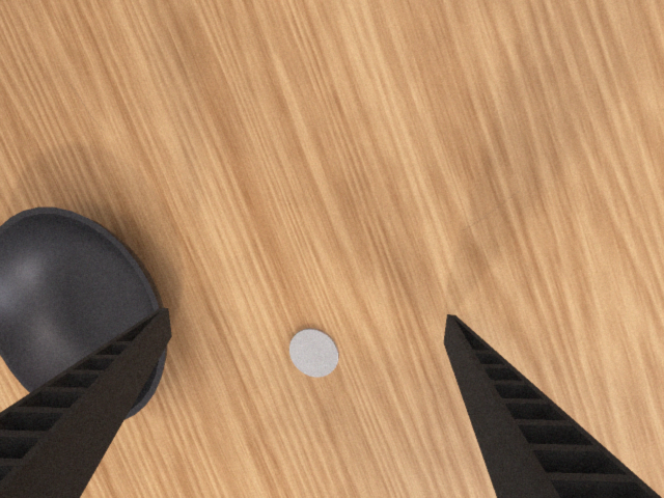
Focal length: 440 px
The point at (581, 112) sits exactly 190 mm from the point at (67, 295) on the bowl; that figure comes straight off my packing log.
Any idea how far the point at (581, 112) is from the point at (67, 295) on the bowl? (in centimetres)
19 cm
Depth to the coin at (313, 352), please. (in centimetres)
15.1 cm
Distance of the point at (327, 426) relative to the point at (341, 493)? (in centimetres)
2.7 cm
